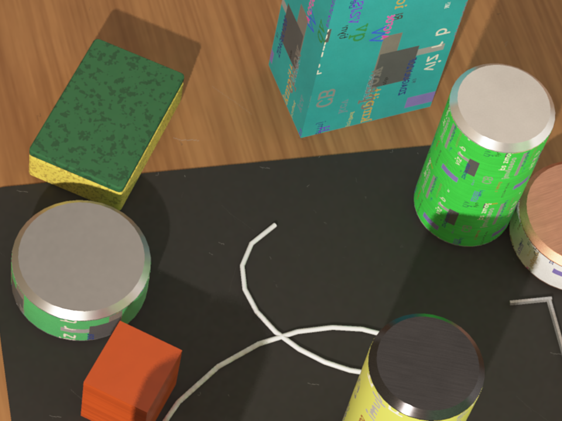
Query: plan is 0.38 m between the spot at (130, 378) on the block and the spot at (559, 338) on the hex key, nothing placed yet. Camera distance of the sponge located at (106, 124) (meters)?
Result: 1.165 metres
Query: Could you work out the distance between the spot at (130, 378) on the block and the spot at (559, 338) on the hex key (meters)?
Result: 0.285 metres
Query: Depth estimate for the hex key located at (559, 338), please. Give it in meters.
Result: 1.157 metres
